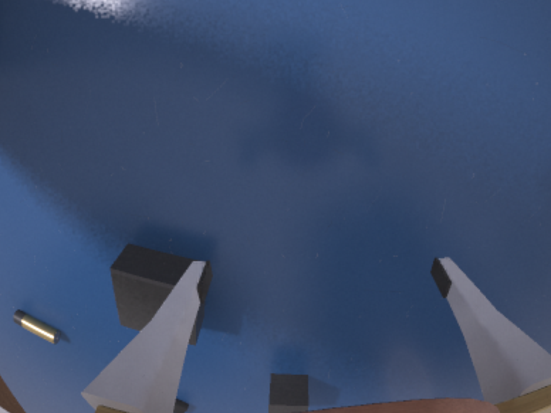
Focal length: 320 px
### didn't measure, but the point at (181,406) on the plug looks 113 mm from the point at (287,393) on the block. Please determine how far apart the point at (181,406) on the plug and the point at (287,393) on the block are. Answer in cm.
12.1cm

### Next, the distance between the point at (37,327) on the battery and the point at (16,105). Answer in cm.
19.5cm

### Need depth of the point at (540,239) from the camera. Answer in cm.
16.1cm

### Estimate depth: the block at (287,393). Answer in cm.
21cm

